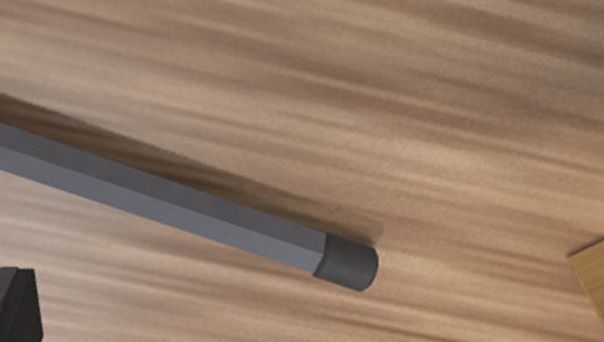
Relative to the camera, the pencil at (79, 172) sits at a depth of 0.169 m.
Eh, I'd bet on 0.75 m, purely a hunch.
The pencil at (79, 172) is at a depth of 0.169 m.
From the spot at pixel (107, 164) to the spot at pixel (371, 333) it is 0.067 m.
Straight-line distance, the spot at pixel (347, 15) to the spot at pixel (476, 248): 0.056 m.
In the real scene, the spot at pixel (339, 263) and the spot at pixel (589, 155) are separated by 0.052 m, point to point.
